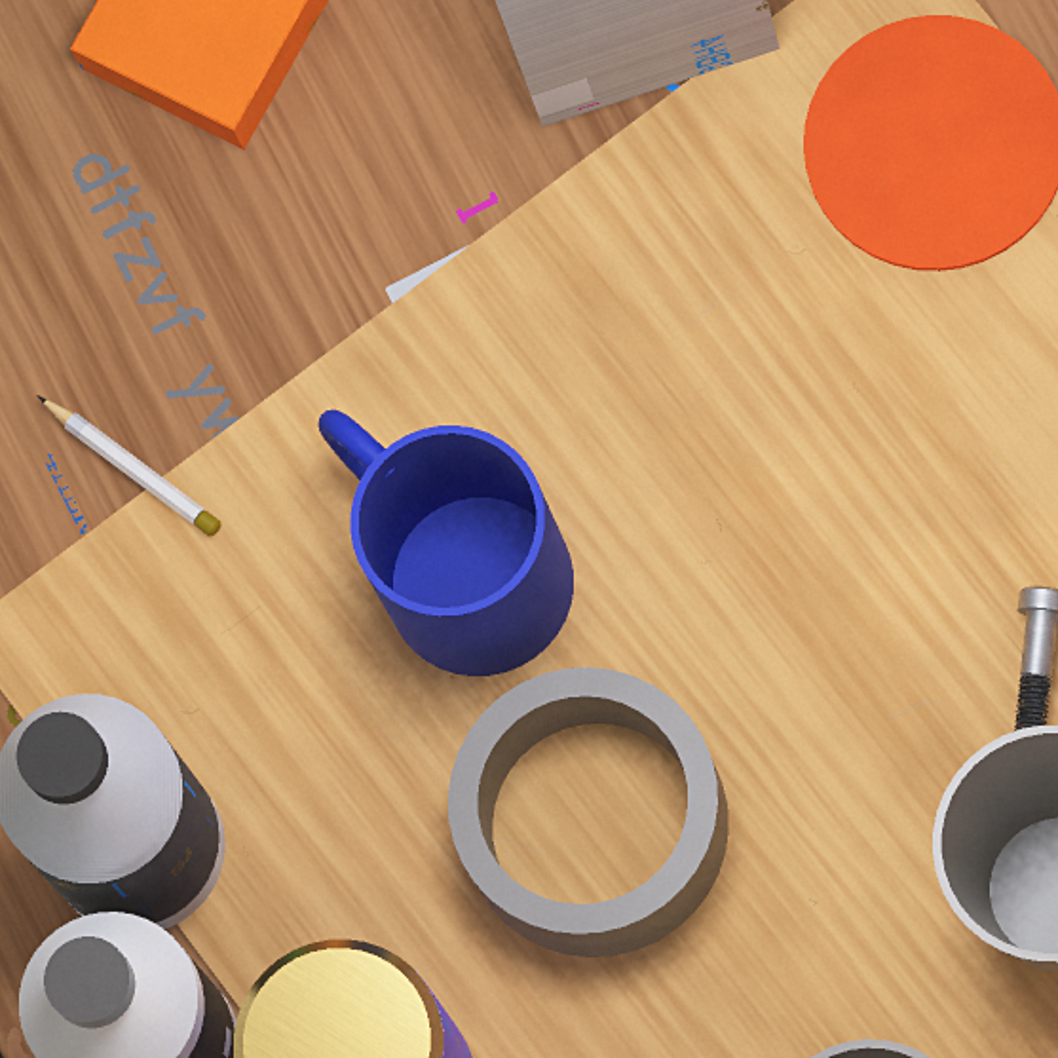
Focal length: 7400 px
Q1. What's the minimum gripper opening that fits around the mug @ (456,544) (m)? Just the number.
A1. 0.07

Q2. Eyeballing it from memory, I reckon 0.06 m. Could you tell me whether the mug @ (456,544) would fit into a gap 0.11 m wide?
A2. Yes

